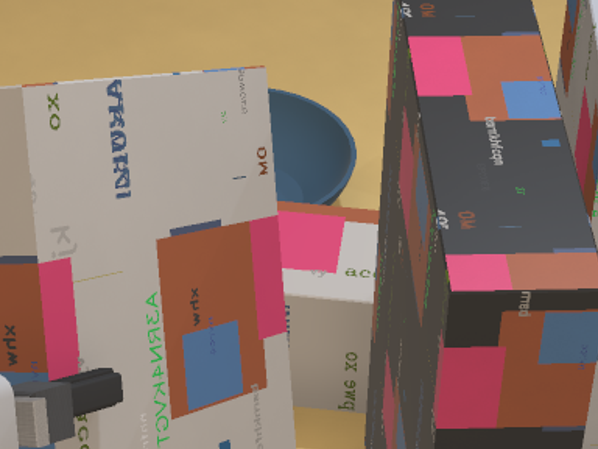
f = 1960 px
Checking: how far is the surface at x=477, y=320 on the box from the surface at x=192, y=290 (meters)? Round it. 0.12
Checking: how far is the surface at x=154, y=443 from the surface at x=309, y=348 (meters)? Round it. 0.27
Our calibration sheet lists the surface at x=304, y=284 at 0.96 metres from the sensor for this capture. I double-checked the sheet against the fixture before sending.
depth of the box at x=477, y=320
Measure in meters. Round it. 0.66
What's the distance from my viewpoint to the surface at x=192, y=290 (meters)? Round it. 0.73
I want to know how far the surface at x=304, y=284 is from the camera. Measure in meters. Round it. 0.96
